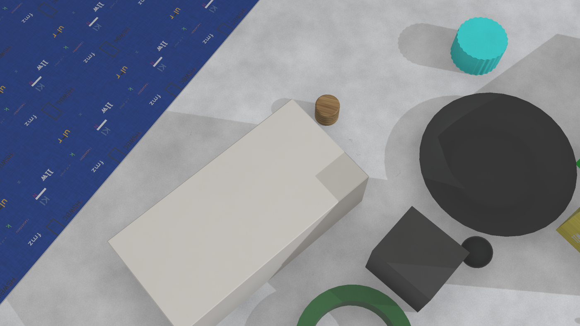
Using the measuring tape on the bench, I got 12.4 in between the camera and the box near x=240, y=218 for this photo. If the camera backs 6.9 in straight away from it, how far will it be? 19.3 in
